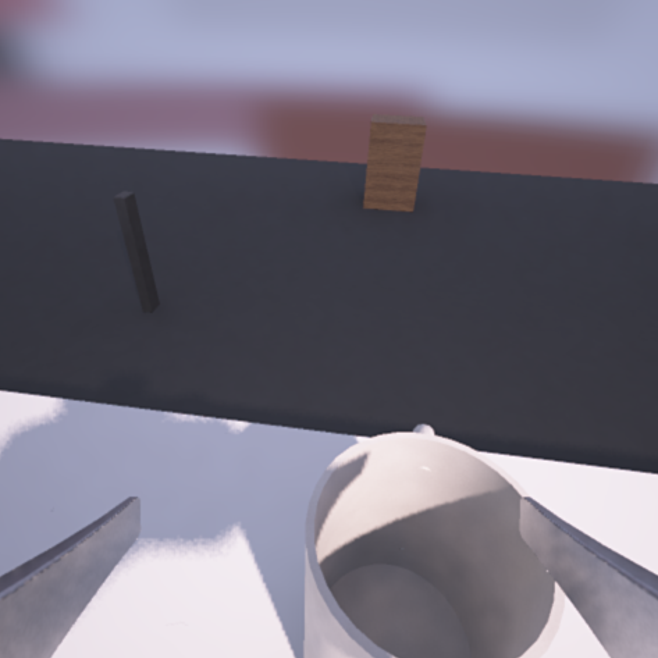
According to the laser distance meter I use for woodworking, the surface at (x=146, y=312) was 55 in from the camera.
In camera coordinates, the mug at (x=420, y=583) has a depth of 7 in.
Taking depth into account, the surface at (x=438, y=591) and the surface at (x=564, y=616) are 2 in apart.
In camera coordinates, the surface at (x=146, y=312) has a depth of 55 in.
